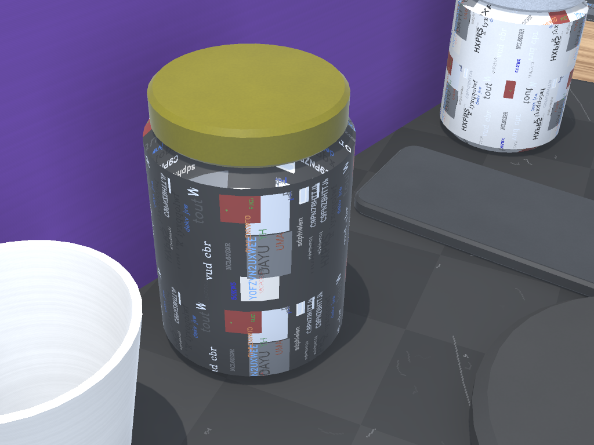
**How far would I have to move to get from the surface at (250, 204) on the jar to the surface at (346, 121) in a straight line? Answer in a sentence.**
Between the surface at (250, 204) on the jar and the surface at (346, 121), the distance is 4.8 cm.

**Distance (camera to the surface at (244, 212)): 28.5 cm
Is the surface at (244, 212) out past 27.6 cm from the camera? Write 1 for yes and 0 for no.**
1

